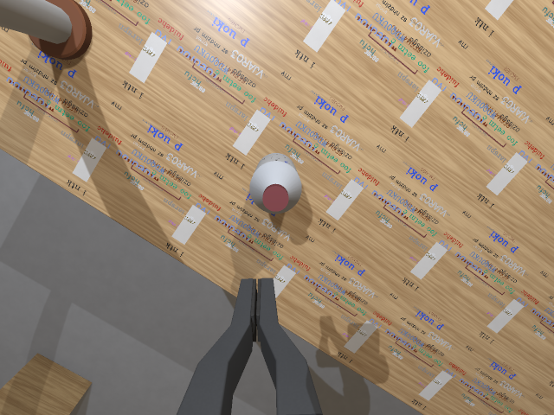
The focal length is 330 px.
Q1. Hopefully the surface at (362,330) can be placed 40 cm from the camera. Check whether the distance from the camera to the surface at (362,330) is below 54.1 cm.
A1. no

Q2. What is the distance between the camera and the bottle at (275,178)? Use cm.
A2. about 40.2 cm

